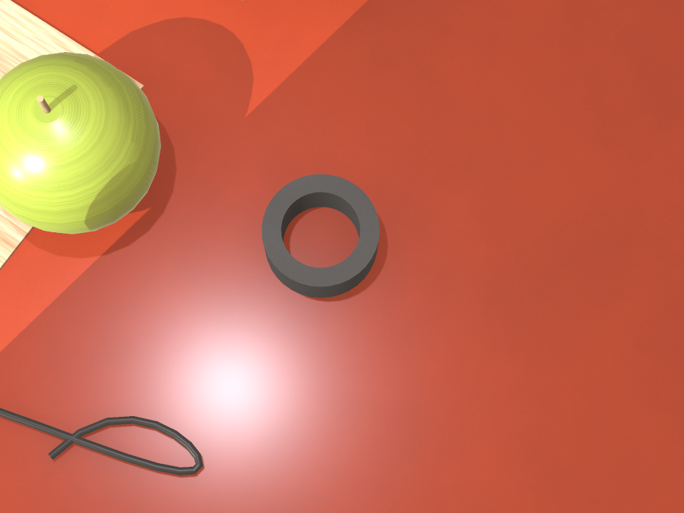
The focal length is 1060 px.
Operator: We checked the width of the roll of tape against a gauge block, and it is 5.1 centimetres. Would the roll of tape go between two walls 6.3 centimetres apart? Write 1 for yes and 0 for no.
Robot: 1
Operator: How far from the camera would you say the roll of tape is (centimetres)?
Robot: 47.9
